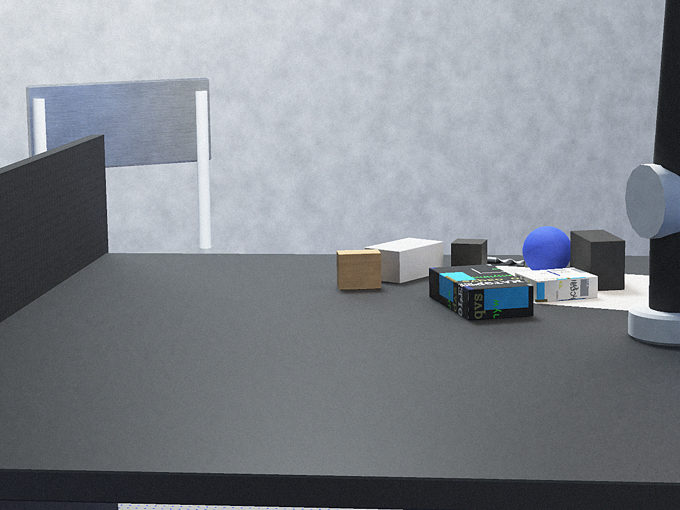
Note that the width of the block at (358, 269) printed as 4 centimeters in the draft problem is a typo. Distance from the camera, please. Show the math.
True size ≈ 6.1 cm
Endpoints: (336, 270), (380, 268)
Size in the image = sqrt((380 - 336)^2 + (270 - 268)^2) = 44 px
Focal length ≈ 1670 px
Depth = focal length * true size / size in the image = 1670 * 6.1 / 44 = 231.5 cm
